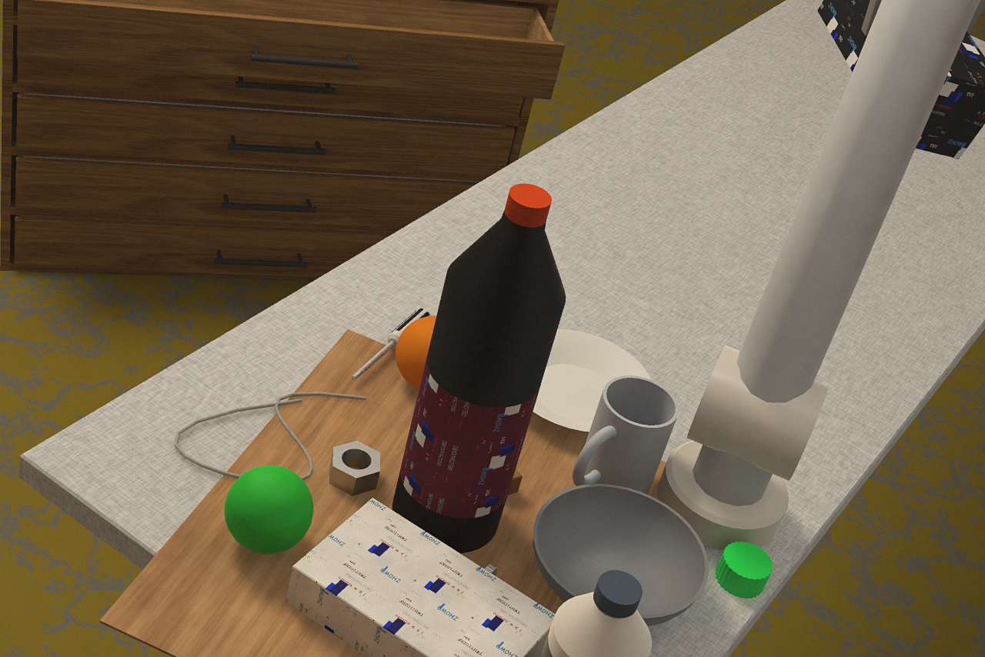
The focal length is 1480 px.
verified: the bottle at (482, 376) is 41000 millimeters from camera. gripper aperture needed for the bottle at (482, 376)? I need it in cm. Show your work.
41000 millimeters can't be right, so I'll go by the picture.
Distance ≈ 108.0 cm
Edge pixels: (428, 348), (541, 382)
Apparent size = √((541 − 428)² + (382 − 348)²) = 118 px
Actual size = distance × apparent size ÷ focal length = 108.0 × 118 ÷ 1480 = 8.6 cm
